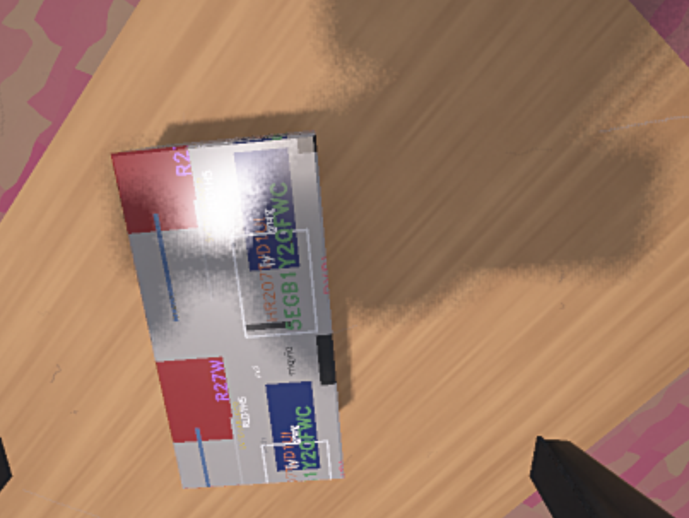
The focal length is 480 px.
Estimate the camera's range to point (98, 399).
0.177 meters
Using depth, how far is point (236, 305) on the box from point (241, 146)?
0.043 meters
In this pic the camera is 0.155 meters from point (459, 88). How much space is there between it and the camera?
0.155 meters
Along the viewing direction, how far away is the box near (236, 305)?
0.131 meters
